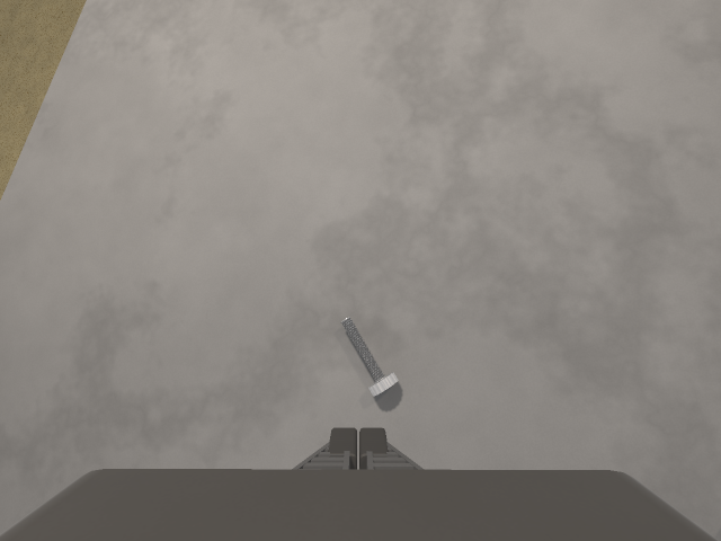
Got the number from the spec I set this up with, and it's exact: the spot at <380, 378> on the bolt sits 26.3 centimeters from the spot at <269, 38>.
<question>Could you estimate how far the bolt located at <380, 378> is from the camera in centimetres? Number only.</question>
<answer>19.2</answer>
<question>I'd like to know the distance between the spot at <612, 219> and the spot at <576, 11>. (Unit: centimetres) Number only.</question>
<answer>14.3</answer>
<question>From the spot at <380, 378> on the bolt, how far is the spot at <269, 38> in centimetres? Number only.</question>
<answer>26.3</answer>
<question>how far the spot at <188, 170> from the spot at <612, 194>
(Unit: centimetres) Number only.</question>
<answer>28.4</answer>
